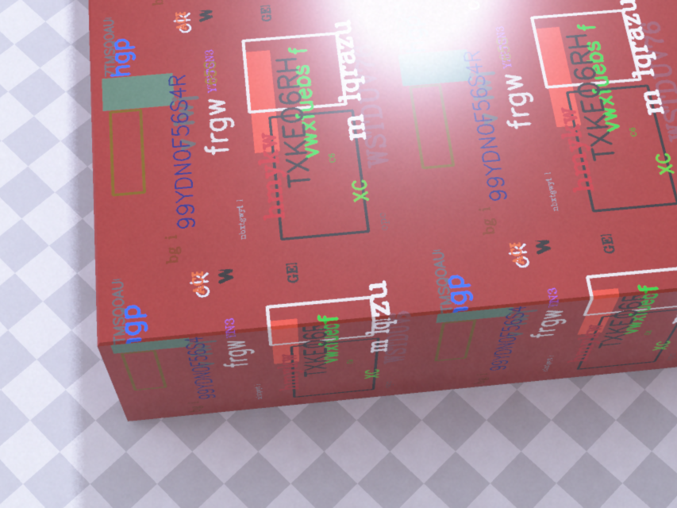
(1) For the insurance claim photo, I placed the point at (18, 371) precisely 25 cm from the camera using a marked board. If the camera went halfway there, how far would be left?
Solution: 12.5 cm.
